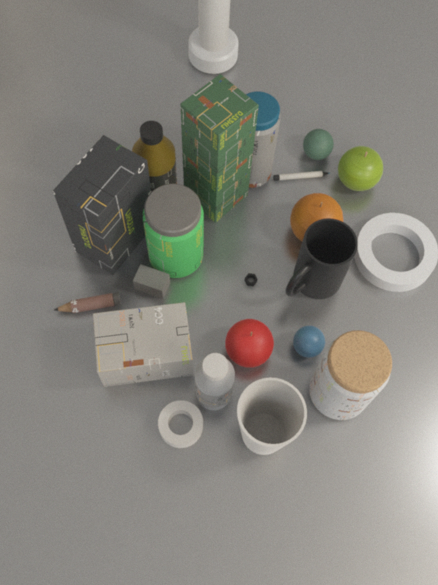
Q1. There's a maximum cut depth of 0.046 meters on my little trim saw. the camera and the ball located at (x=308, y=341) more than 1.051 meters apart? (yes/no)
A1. No.

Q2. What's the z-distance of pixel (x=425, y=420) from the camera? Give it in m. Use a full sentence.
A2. The camera sees pixel (x=425, y=420) at a depth of 0.87 meters.

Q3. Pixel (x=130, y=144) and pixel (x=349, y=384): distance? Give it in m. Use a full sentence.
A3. From pixel (x=130, y=144) to pixel (x=349, y=384) it is 0.526 meters.

